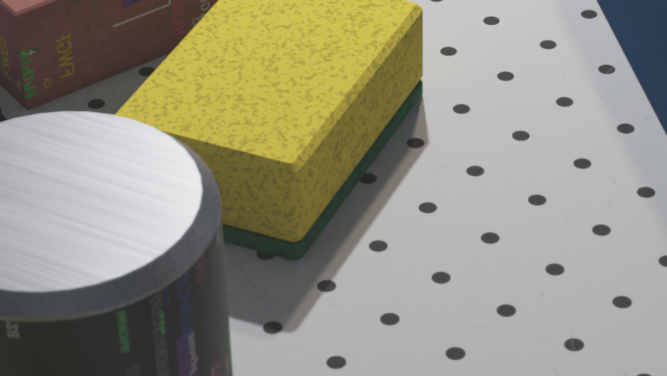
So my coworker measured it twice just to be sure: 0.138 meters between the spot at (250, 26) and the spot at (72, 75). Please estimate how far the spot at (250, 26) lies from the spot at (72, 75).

0.138 meters

